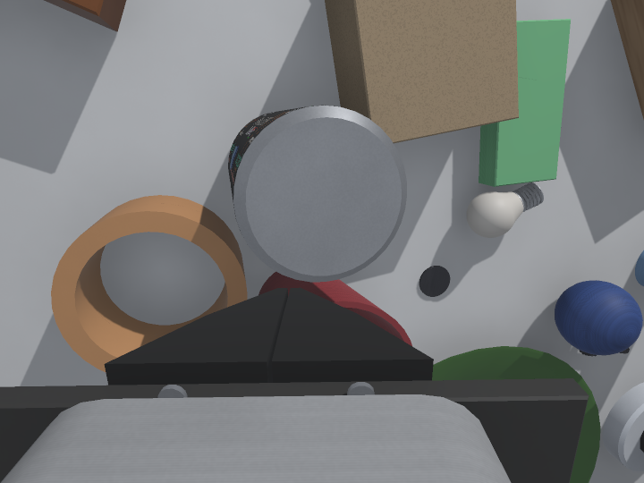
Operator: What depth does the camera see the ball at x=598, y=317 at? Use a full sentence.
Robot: The camera depth at the ball at x=598, y=317 is 299 mm.
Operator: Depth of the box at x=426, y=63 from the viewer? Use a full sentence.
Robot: The box at x=426, y=63 is at a depth of 216 mm.
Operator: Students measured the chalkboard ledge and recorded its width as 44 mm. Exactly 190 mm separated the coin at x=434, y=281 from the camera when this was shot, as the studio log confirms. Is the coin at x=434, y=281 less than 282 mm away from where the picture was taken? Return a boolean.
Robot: True
